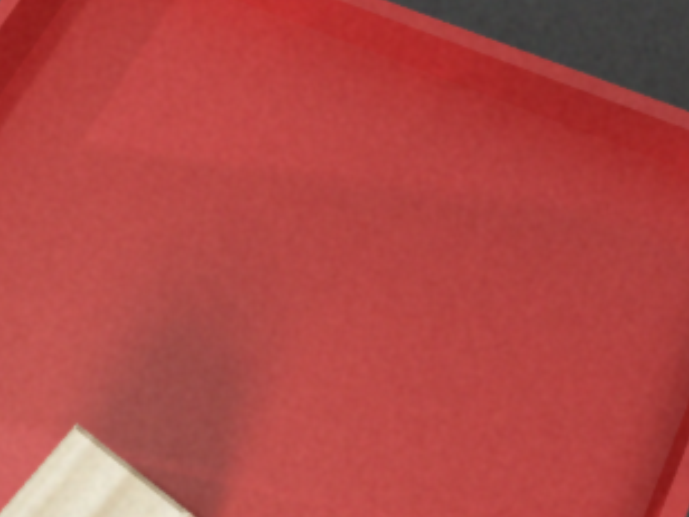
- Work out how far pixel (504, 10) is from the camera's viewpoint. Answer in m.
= 0.261
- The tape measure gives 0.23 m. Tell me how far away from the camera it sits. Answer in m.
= 0.23
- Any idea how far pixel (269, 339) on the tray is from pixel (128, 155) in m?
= 0.055
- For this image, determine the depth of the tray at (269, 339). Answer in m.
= 0.192
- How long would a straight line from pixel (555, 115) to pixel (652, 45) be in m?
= 0.033
